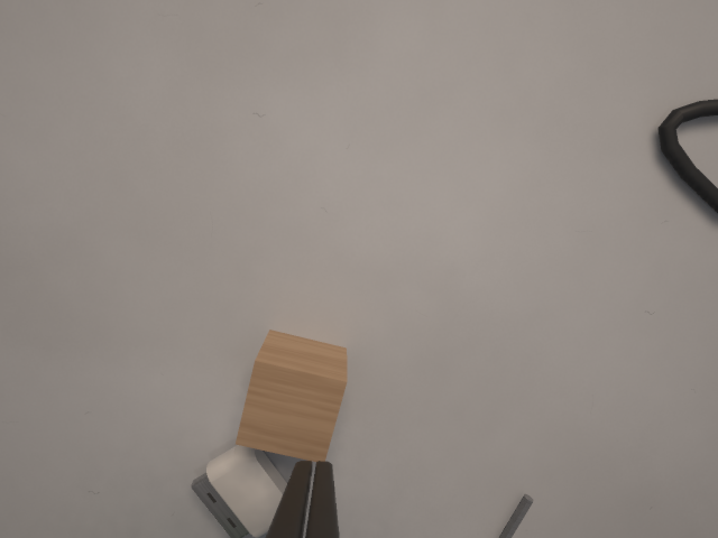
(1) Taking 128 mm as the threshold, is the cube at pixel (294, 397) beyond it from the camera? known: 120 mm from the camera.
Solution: nope
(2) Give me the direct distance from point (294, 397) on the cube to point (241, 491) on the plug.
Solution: 44 mm
